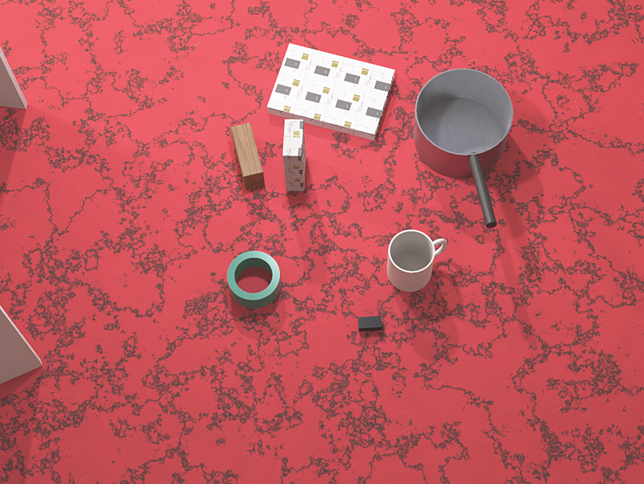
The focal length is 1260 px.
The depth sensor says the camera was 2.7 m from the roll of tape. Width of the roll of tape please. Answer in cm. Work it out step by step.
Depth ≈ 270.0 cm (your figure)
Opposite edges: (228, 283), (279, 275)
Apparent size = √((279 − 228)² + (283 − 275)²) = 52 px
Actual size = depth × apparent size ÷ focal length = 270.0 × 52 ÷ 1260 = 11.1 cm
